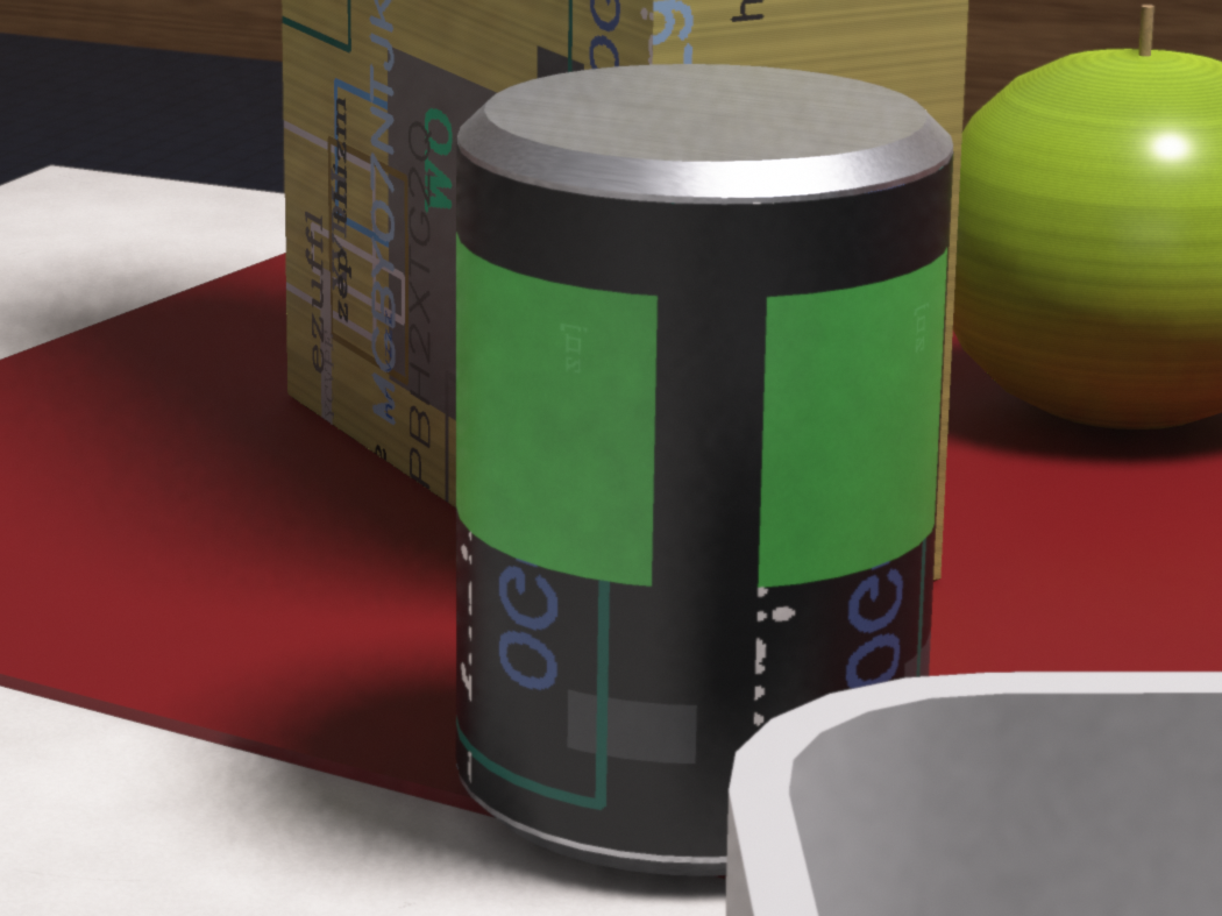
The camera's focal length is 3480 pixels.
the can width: 0.072 m
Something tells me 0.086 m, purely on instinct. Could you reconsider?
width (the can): 0.072 m
